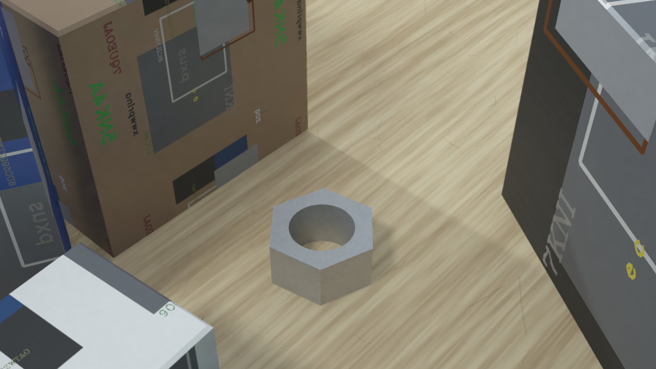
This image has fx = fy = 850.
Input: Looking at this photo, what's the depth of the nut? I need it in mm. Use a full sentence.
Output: The camera sees the nut at a depth of 228 millimeters.
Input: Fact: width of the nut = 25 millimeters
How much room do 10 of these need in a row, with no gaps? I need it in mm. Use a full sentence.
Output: That comes to 250 millimeters.
